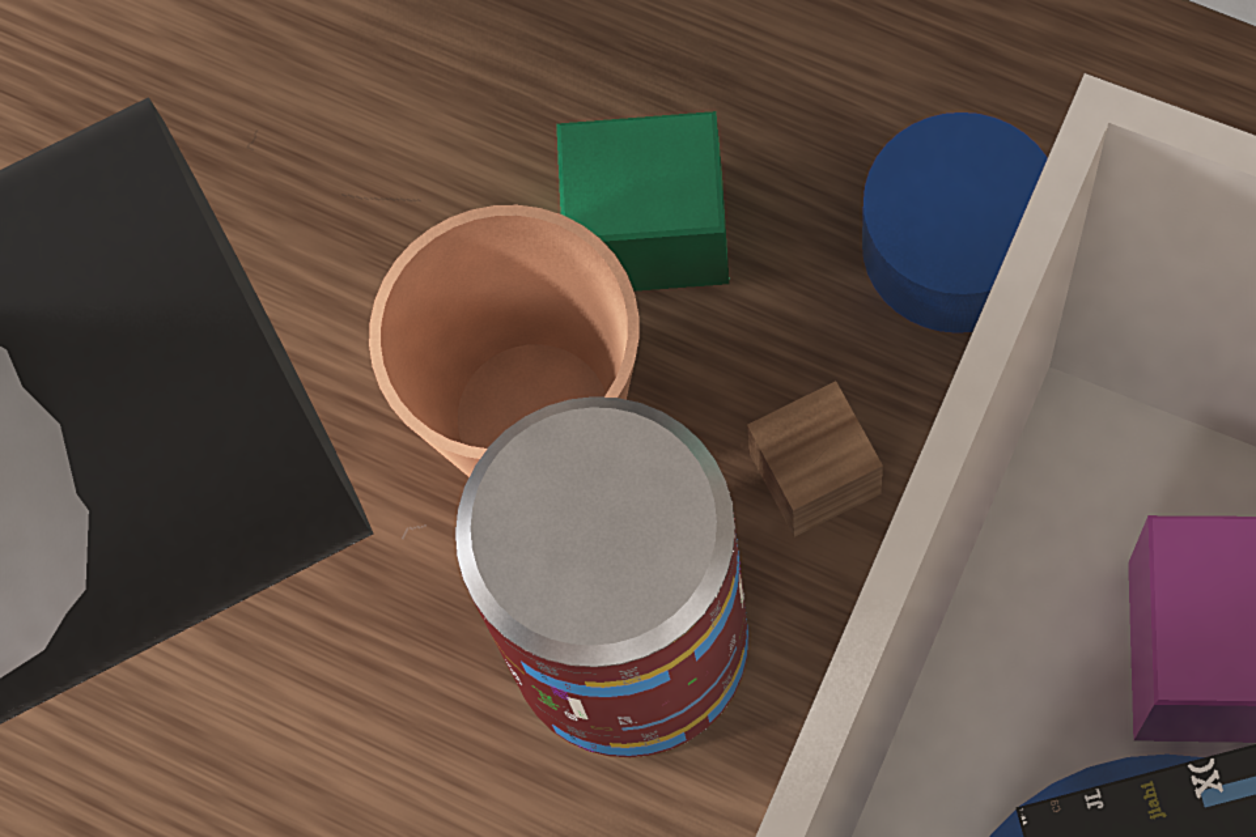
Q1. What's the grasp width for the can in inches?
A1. About 2.5 inches.

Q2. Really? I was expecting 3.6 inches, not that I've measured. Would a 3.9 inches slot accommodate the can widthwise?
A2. Yes.

